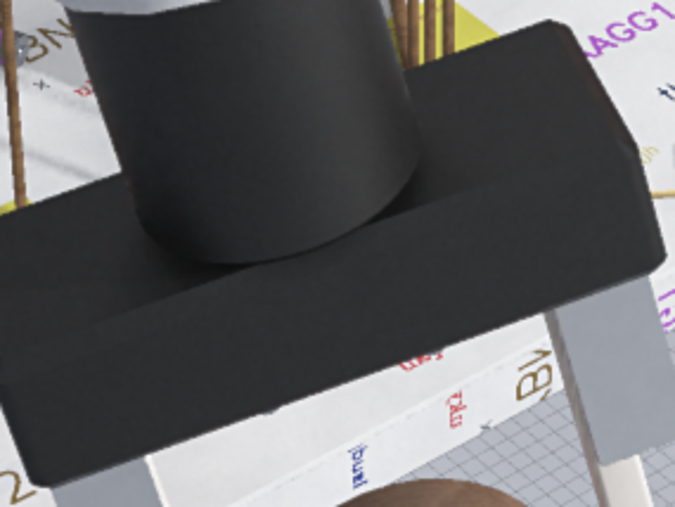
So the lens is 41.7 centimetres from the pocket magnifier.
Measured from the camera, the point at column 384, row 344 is 83.2 centimetres away.
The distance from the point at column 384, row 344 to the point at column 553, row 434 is 198.8 centimetres.
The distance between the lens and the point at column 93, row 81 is 81.1 centimetres.
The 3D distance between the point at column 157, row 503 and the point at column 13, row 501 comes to 63.8 centimetres.
